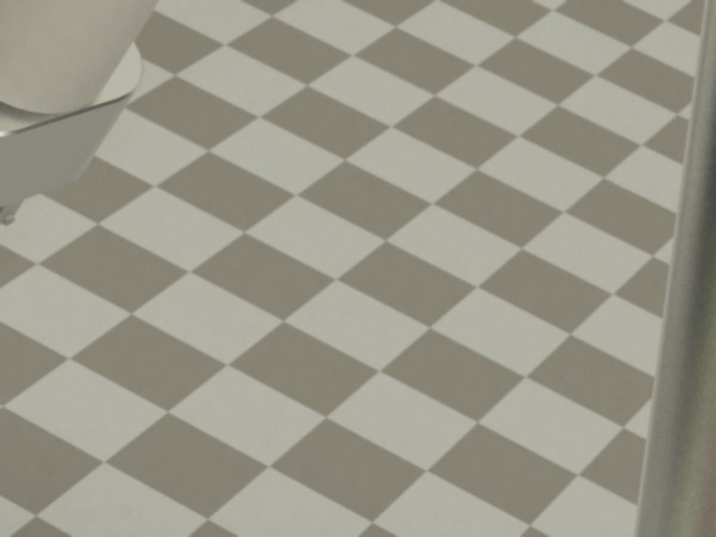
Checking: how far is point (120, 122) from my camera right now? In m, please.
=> 1.4
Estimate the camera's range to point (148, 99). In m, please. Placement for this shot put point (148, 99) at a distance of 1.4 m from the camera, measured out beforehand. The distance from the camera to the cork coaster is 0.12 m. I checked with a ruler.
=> 1.4
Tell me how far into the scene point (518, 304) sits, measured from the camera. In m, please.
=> 1.33
